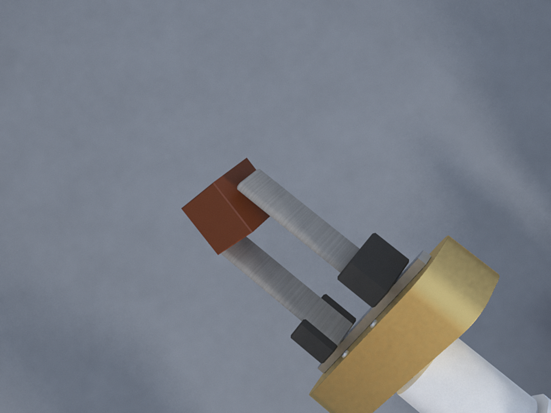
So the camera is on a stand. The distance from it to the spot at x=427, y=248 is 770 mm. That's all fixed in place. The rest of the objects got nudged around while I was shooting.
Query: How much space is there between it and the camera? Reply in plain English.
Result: The spot at x=427, y=248 is at a depth of 770 mm.
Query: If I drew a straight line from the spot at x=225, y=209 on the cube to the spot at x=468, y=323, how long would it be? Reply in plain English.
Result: The segment joining the spot at x=225, y=209 on the cube and the spot at x=468, y=323 has a length of 147 mm.
